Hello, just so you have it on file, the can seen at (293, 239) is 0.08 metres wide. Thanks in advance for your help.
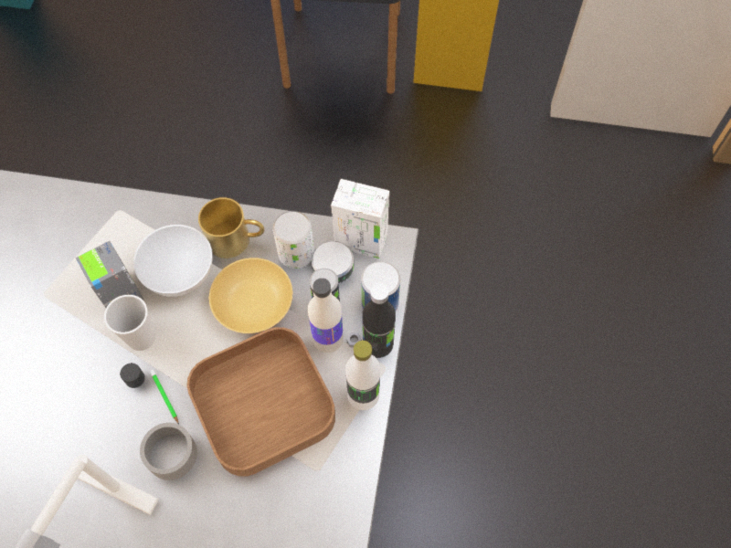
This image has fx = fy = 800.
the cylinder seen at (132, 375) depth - 1.74 metres.
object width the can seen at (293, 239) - 0.08 metres.
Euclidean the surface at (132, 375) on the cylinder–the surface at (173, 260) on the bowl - 0.31 metres.
